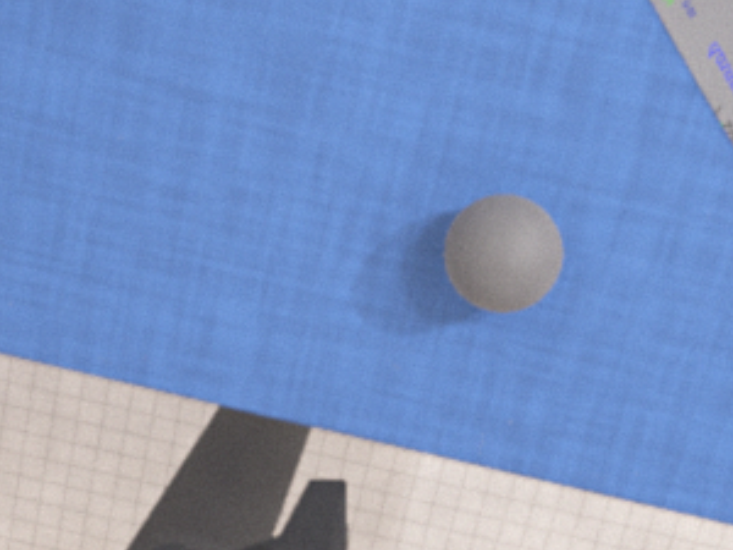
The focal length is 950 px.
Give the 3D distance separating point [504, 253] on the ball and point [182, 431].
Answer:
92.9 centimetres
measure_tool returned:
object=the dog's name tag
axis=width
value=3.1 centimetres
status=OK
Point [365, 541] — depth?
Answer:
117.8 centimetres
